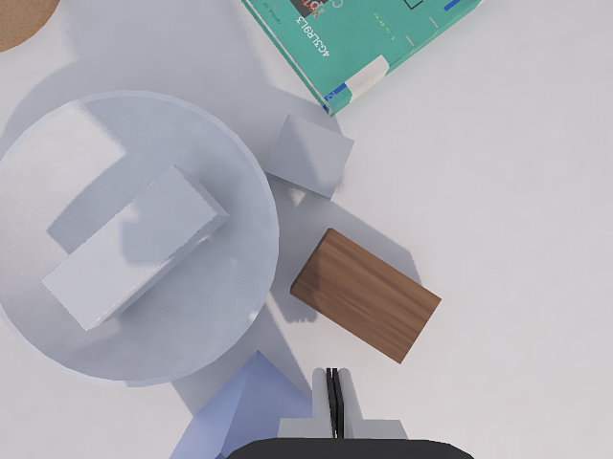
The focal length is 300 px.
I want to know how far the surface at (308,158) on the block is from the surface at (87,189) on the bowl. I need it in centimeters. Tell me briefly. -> About 12 cm, straight-line.
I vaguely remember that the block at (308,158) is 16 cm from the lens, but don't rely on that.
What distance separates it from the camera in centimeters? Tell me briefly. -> It's roughly 15.1 cm from the lens.
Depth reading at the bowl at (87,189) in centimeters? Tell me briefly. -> 16.1 cm or so.
